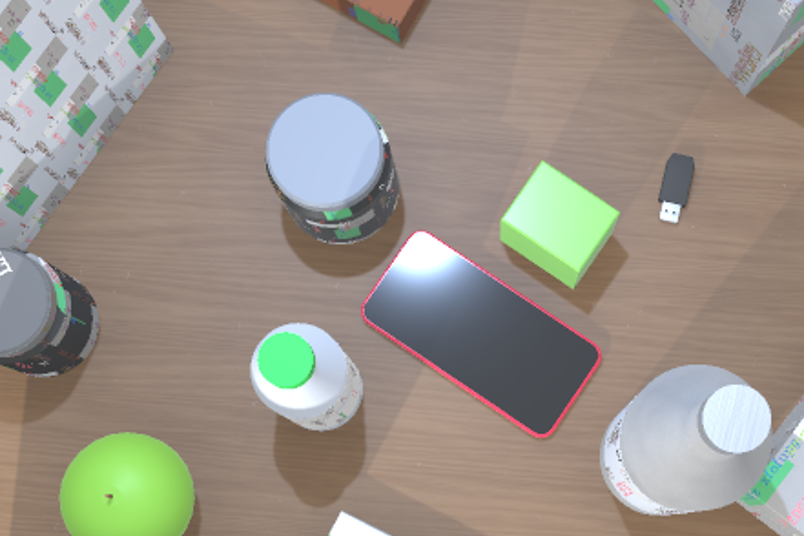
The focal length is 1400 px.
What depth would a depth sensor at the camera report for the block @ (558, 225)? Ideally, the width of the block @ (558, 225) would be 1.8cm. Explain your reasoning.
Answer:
Physical size ≈ 6.1 cm
Opposite edges: (518, 197), (599, 253)
Apparent size = √((599 − 518)² + (253 − 197)²) = 98 px
Distance from the camera = focal length × physical size / apparent size = 1400 × 6.1 / 98 = 87.1 cm
